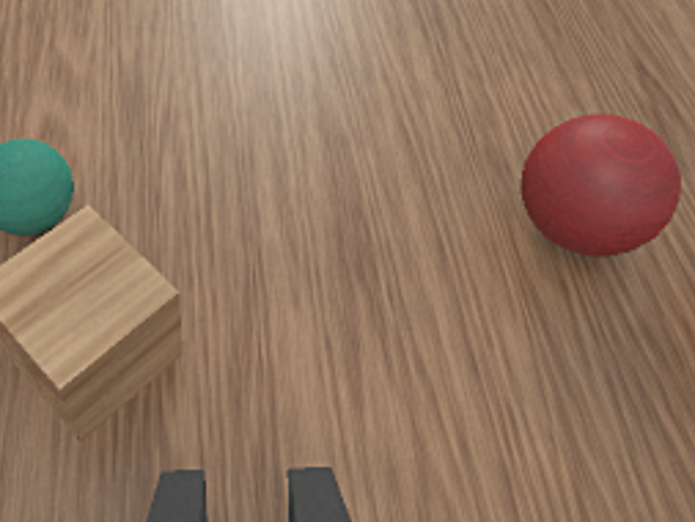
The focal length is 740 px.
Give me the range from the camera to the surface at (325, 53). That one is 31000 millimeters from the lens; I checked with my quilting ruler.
31000 millimeters can't be right. It looks like about 378 millimeters.

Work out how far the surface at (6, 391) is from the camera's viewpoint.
~260 millimeters

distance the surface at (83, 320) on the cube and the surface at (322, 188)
~136 millimeters

